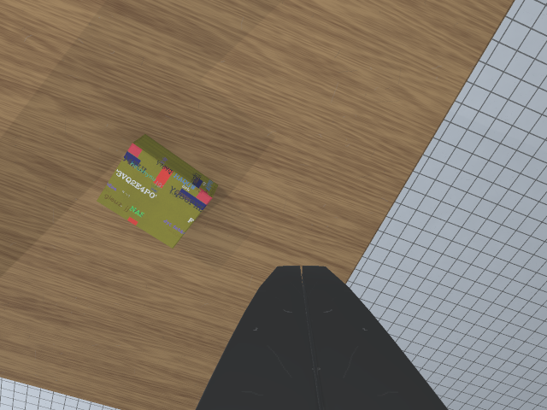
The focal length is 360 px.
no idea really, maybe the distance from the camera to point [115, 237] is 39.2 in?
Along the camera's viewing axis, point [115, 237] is 11.6 in out.
